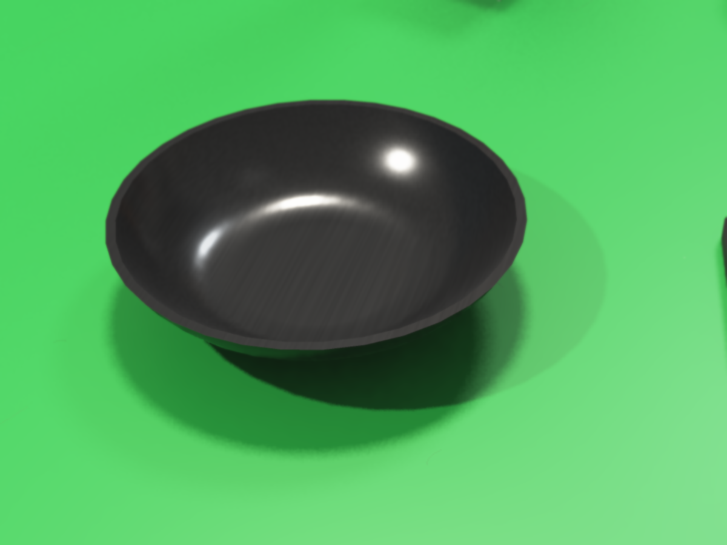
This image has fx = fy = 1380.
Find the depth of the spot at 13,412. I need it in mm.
around 371 millimeters

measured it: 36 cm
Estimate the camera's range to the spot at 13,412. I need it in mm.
360 millimeters

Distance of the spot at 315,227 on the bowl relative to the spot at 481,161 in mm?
around 53 millimeters

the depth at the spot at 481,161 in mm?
around 404 millimeters

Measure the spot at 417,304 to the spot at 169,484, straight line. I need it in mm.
around 88 millimeters

